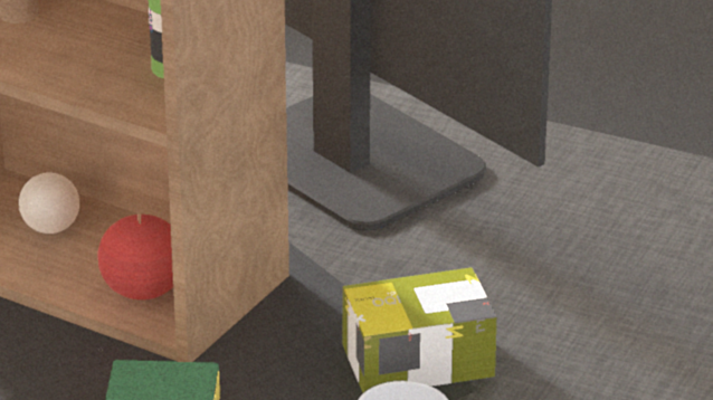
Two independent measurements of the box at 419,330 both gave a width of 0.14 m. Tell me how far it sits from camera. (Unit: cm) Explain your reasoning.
Real span: about 14.0 cm (given)
Endpoints: (344, 342), (496, 320)
Span in pixels = sqrt((496 - 344)^2 + (342 - 320)^2) = 154 px
Focal length: about 2910 px
Distance from the camera = focal length * real span / span in pixels = 2910 * 14.0 / 154 = 264.5 cm
